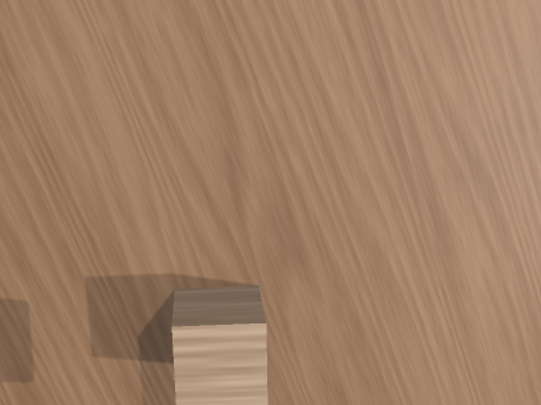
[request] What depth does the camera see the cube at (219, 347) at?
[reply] Around 180 mm
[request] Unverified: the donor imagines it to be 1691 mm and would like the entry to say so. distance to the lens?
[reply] Around 180 mm
